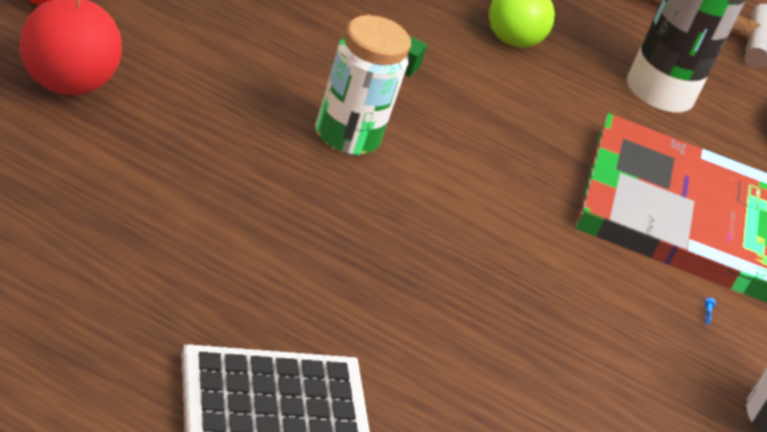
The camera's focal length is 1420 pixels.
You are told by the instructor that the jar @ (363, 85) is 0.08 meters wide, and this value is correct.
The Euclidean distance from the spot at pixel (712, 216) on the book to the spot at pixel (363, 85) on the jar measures 0.47 meters.
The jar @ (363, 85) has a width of 0.08 meters.
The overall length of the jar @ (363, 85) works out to 0.17 meters.
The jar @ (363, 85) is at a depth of 1.63 meters.
